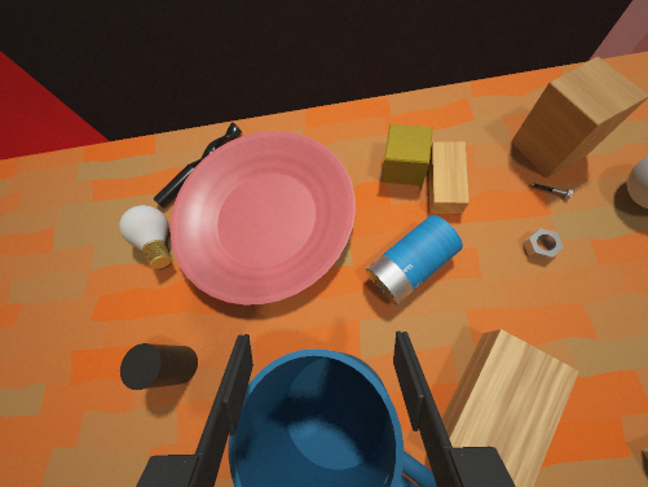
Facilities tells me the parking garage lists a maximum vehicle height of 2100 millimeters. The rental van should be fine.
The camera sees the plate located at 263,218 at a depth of 264 millimeters.
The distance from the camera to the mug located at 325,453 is 197 millimeters.
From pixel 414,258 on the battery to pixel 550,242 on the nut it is 106 millimeters.
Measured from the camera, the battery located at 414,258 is 204 millimeters away.
